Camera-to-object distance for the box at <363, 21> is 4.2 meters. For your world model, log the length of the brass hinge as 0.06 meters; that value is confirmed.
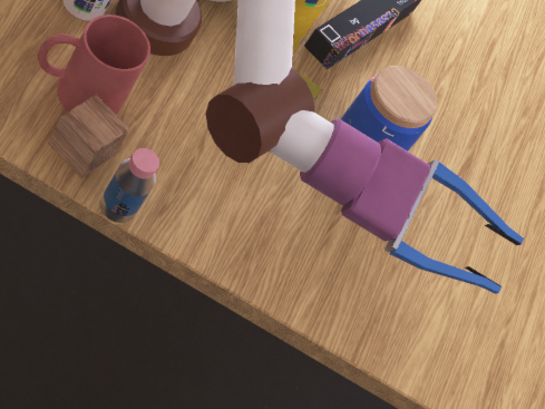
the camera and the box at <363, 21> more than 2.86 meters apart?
Yep
